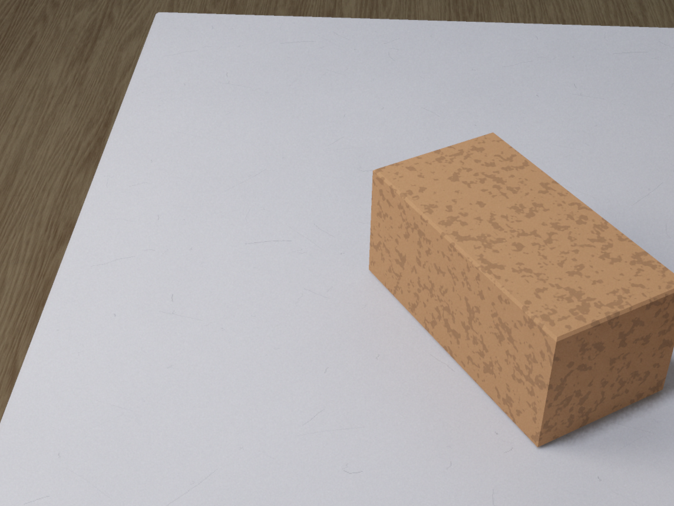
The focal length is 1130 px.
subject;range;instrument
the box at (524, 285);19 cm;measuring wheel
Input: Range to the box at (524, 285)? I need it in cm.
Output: 19 cm
